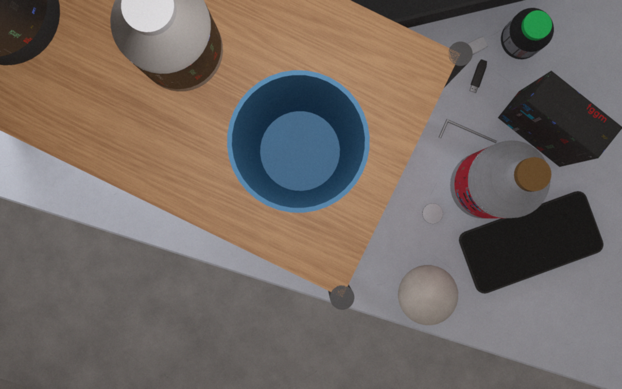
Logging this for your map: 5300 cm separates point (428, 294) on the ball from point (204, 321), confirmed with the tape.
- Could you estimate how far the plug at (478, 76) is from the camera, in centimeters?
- Approximately 130.5 cm
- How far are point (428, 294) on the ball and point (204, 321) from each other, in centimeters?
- Roughly 86.2 cm. The 5300 cm figure must have the wrong number or unit.
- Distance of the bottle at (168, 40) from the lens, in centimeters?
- Approximately 67.7 cm
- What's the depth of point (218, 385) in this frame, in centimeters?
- Approximately 203 cm
